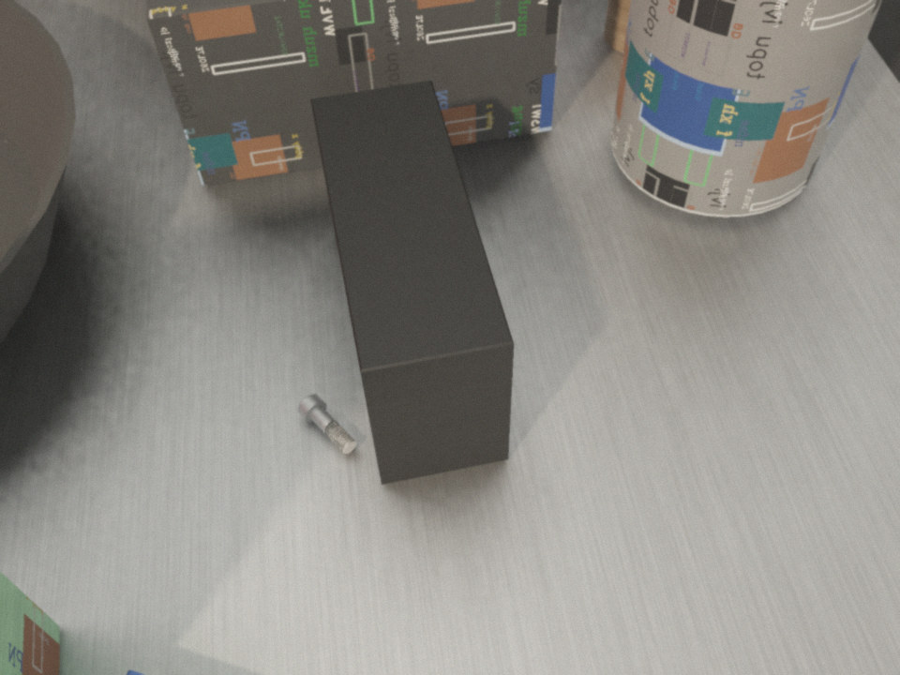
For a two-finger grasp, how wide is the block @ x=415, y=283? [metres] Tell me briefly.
roughly 0.037 m
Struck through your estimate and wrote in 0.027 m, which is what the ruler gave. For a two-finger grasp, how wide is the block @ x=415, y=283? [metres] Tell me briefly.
0.027 m wide.
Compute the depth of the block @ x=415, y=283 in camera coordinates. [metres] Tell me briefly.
0.168 m from the camera.
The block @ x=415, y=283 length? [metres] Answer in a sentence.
It's 0.085 m long.
